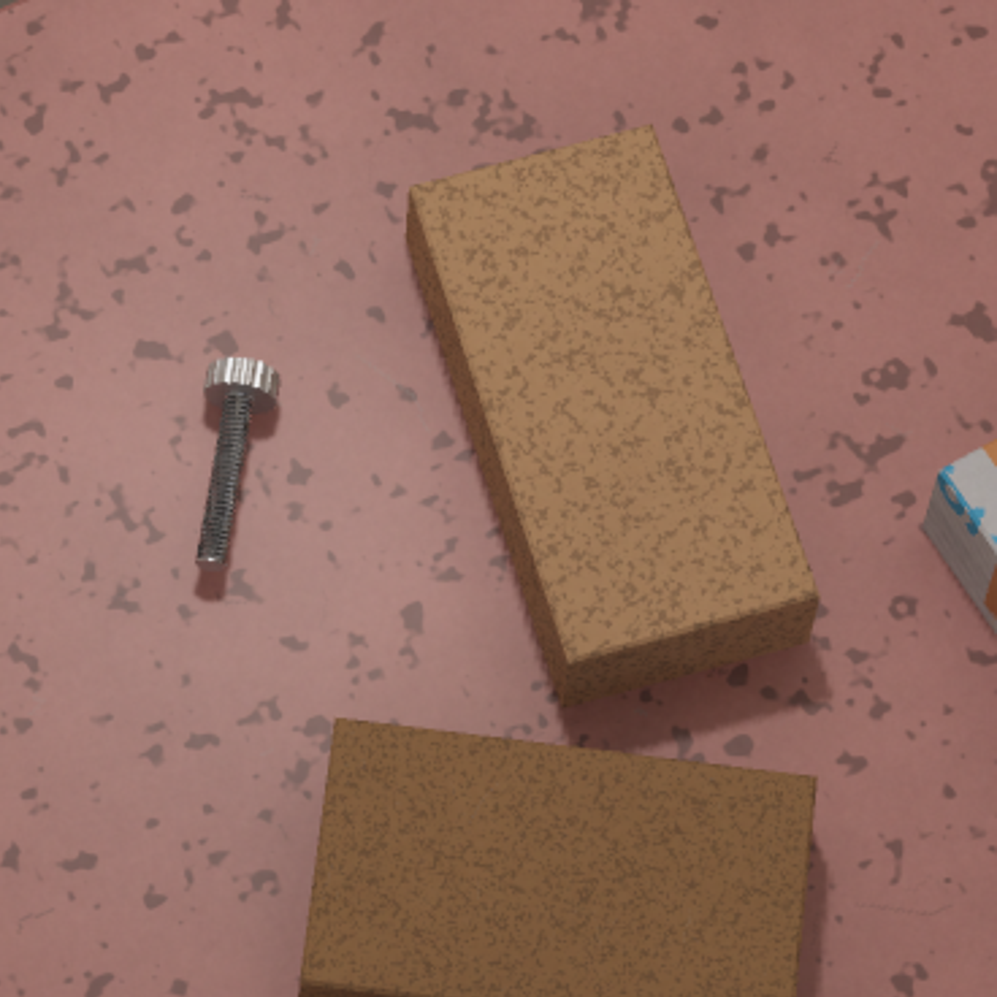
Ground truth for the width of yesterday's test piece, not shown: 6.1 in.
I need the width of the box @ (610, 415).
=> 2 in
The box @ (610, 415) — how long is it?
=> 4.1 in
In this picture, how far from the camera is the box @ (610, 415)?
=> 42 in
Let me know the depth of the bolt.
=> 42.7 in
